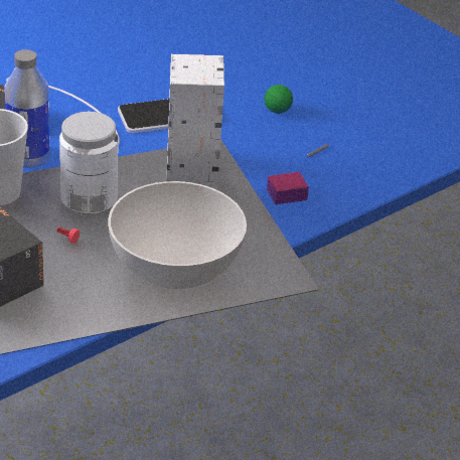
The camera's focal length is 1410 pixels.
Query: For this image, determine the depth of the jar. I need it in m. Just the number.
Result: 1.84
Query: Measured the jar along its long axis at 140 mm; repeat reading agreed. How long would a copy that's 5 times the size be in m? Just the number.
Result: 0.7
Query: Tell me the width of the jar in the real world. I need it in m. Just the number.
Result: 0.08
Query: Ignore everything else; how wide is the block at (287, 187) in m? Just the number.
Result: 0.05
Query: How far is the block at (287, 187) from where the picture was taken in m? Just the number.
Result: 1.98
